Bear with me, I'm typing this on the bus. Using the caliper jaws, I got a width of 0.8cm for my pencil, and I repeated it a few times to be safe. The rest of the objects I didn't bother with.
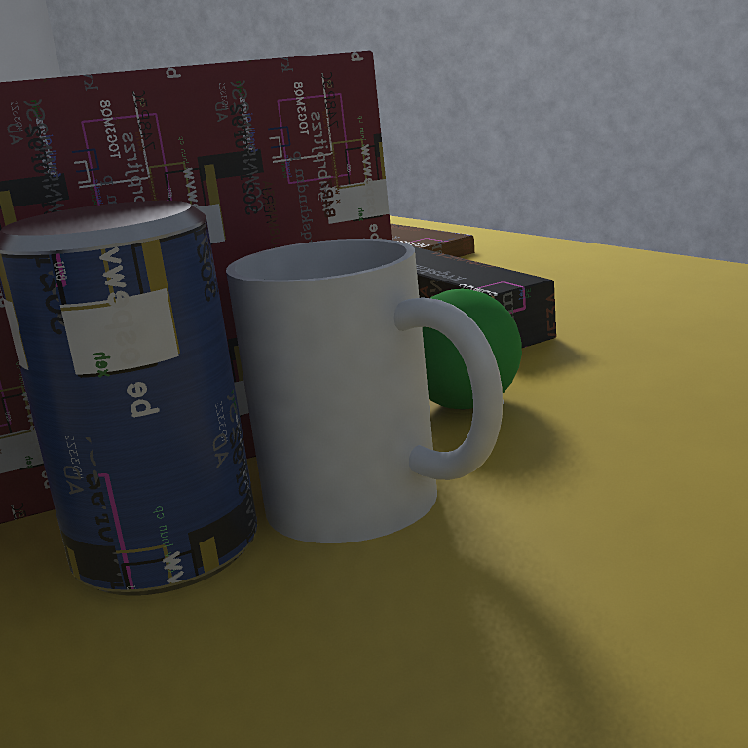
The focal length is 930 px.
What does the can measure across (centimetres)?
Around 6.3cm, I'd say.
